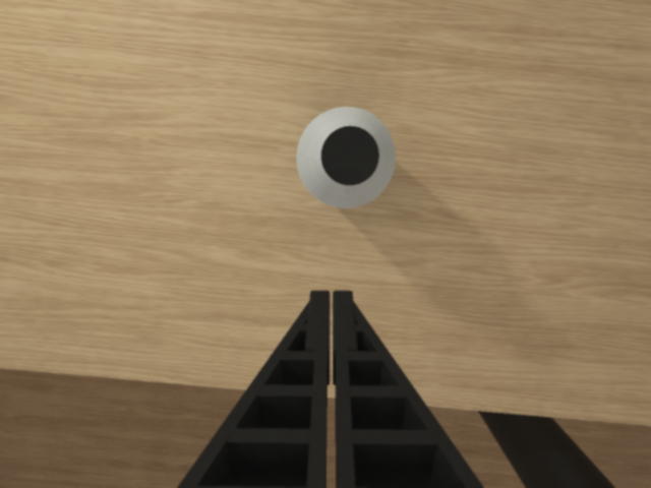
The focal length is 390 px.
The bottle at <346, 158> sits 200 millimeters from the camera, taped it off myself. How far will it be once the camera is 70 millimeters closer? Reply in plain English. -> It works out to 130 millimeters.
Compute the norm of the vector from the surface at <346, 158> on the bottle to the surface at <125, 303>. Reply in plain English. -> In the real scene, the surface at <346, 158> on the bottle and the surface at <125, 303> are separated by 288 millimeters, point to point.
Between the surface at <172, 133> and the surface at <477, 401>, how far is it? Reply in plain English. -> Measured point to point, the surface at <477, 401> and the surface at <172, 133> are 389 millimeters apart.
